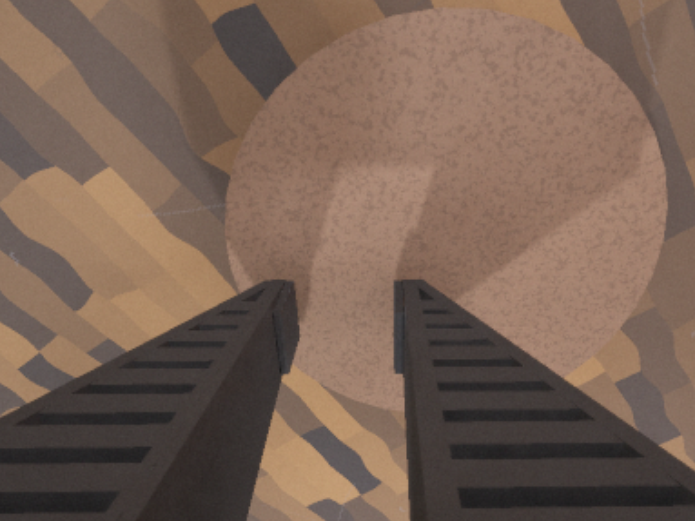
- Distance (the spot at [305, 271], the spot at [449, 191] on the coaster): 39 millimetres.
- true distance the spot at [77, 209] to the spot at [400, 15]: 87 millimetres.
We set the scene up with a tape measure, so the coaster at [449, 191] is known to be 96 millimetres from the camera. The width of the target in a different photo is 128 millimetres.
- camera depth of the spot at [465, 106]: 88 millimetres.
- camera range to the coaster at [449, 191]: 96 millimetres.
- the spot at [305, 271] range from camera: 109 millimetres.
